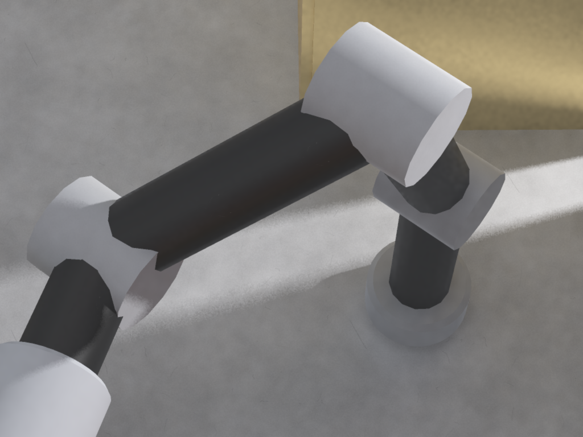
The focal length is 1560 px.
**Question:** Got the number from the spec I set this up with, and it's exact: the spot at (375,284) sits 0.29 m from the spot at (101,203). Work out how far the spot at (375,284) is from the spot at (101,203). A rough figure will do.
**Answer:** Going straight from the spot at (375,284) to the spot at (101,203) covers 0.29 m.

